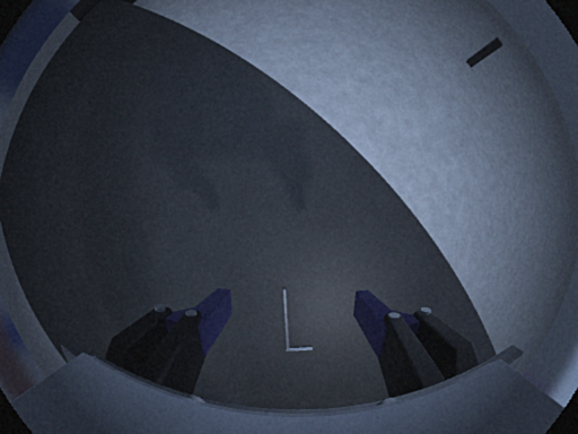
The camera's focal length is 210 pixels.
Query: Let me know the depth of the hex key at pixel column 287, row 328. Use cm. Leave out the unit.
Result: 19.2
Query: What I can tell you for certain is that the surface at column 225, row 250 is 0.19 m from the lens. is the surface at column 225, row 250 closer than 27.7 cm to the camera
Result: yes
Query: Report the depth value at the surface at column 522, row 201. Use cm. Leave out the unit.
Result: 85.5
